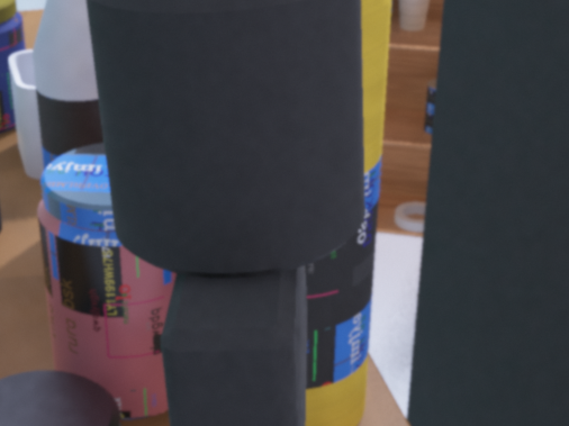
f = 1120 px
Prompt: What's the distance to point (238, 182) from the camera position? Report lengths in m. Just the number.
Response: 0.264

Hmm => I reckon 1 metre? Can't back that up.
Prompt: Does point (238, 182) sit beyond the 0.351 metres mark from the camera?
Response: No.

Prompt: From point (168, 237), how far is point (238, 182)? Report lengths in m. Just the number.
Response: 0.024

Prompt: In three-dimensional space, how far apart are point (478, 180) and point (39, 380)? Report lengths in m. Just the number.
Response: 0.83

